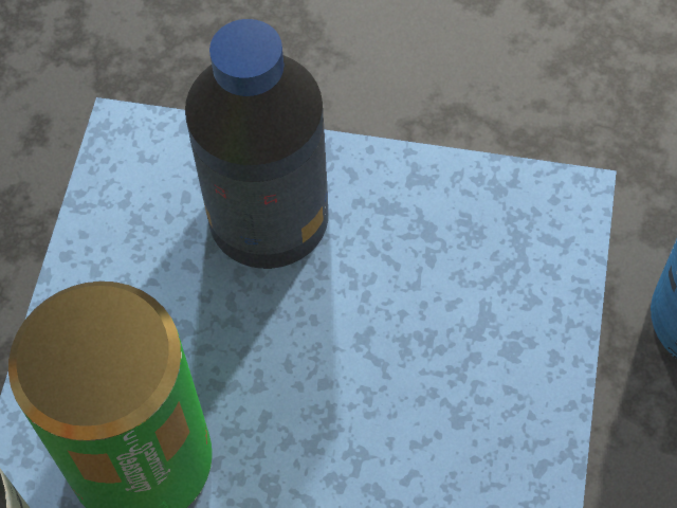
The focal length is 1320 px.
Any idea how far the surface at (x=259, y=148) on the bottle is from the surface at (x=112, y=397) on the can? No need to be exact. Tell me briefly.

Approximately 13 cm.

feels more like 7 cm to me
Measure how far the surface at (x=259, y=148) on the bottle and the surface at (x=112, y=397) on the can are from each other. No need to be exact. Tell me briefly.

Estimated: 13 cm.

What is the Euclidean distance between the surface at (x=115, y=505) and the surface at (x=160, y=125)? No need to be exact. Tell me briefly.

~22 cm

